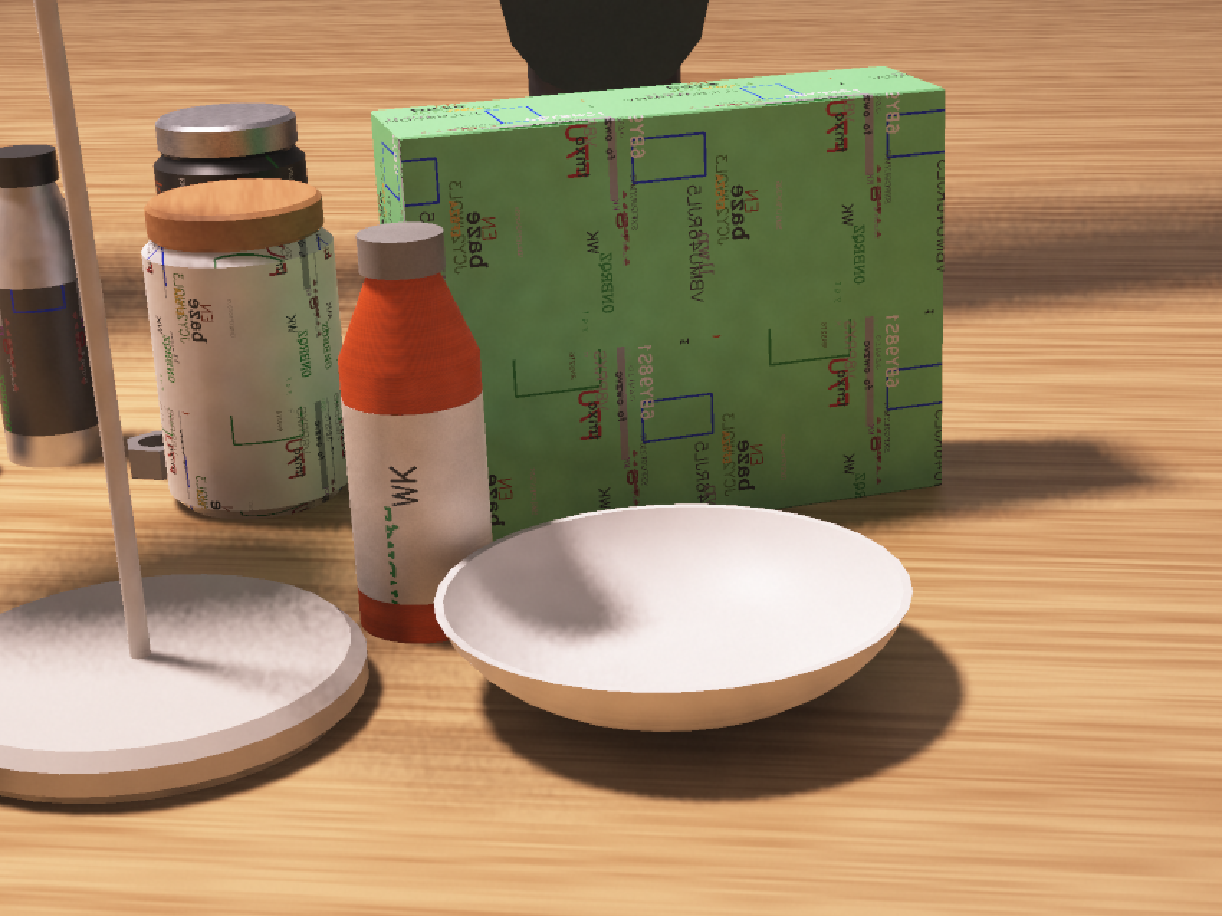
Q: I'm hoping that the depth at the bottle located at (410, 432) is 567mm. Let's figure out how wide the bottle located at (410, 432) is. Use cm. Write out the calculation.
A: Depth ≈ 75.5 cm
Edge pixels: (343, 438), (484, 427)
Size in pixels = √((484 - 343)² + (438 - 427)²) = 141 px
Focal length ≈ 2160 px
True size = depth · size in pixels / focal length = 75.5 · 141 / 2160 = 4.9 cm
